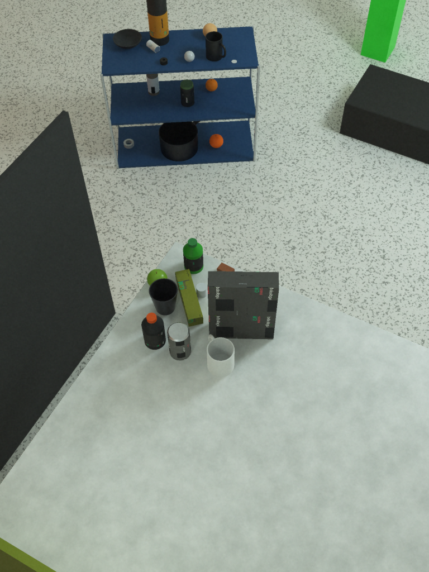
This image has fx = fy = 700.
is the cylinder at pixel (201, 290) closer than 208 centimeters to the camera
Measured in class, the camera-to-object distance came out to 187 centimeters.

Yes.

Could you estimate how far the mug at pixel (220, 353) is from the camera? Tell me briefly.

The camera sees the mug at pixel (220, 353) at a depth of 179 centimeters.

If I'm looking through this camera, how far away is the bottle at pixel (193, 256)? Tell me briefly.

Relative to the camera, the bottle at pixel (193, 256) sits at a depth of 188 centimeters.

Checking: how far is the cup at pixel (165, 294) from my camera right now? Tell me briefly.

The distance from the camera to the cup at pixel (165, 294) is 188 centimeters.

